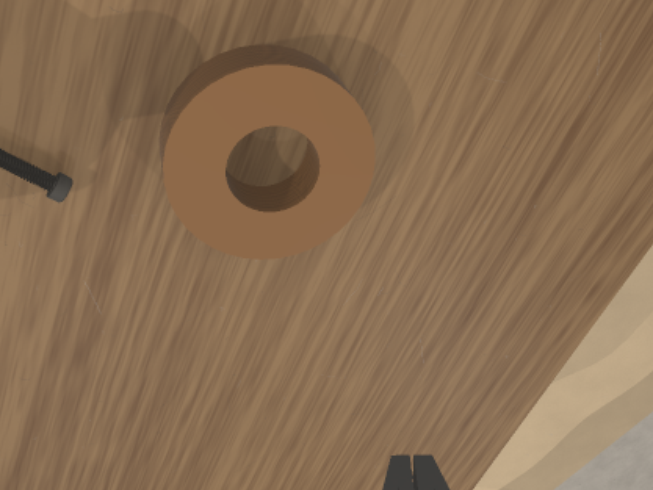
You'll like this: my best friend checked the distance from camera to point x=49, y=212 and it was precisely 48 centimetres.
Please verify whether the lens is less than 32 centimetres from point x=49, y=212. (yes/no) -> No
